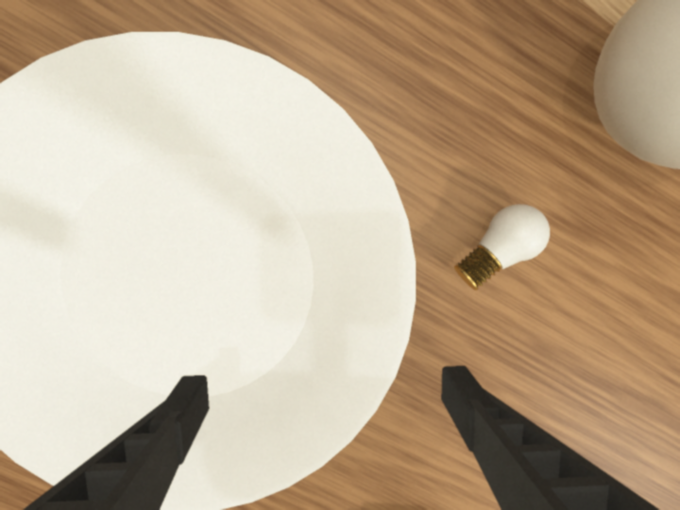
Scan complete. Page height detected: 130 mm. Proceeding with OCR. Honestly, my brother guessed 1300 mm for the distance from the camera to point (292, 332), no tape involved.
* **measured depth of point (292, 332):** 185 mm
